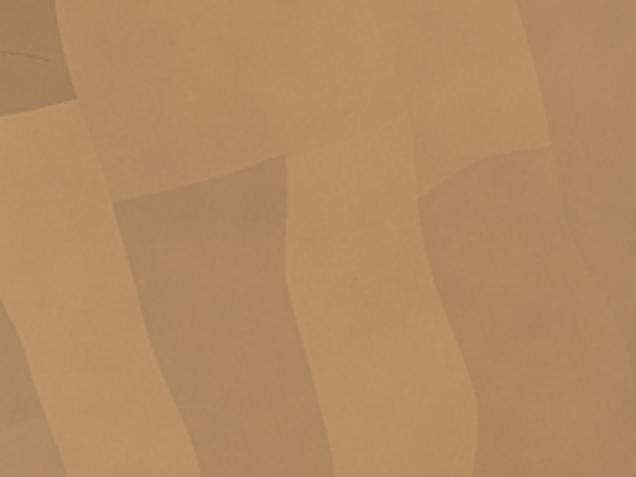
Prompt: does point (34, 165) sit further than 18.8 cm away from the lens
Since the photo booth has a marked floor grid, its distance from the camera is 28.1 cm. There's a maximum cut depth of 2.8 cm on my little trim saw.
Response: Yep.

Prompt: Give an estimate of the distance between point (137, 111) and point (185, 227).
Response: 3.3 cm.

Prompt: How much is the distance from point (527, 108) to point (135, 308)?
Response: 11.3 cm.

